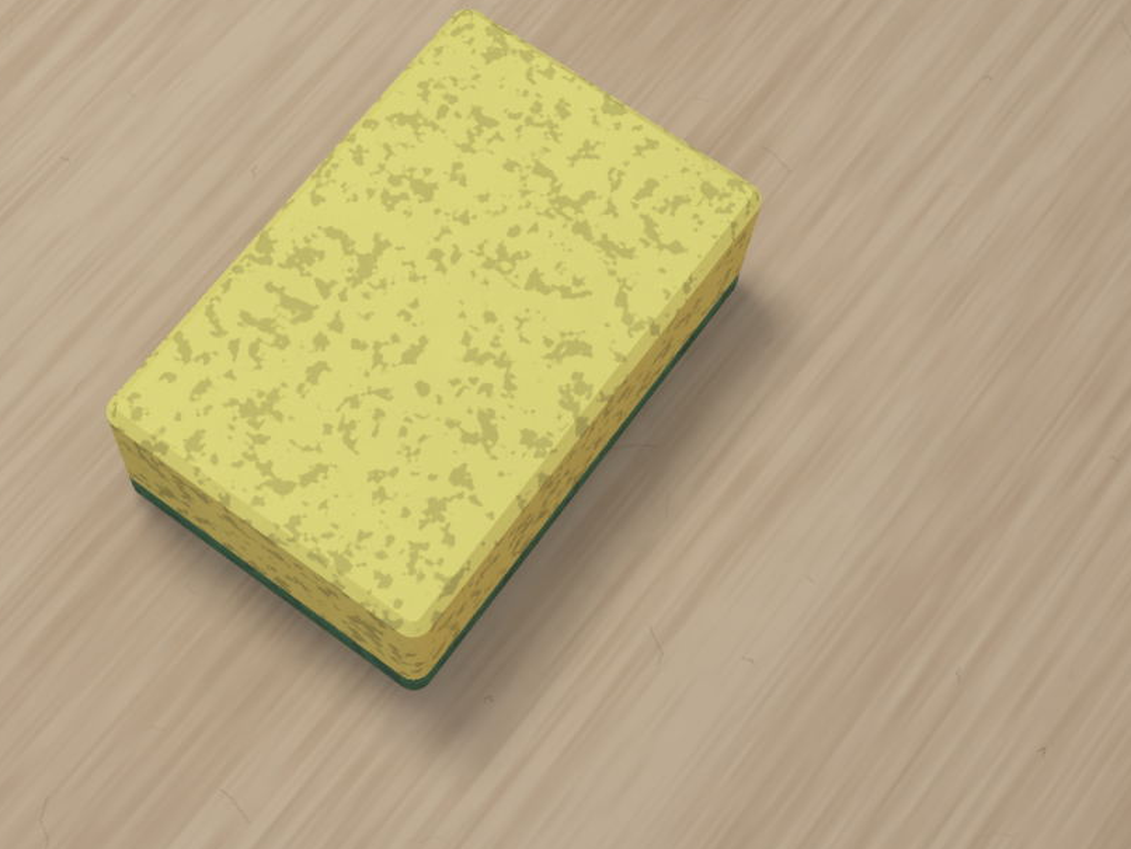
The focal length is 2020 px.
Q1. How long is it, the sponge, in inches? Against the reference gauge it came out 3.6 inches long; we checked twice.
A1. 3.6

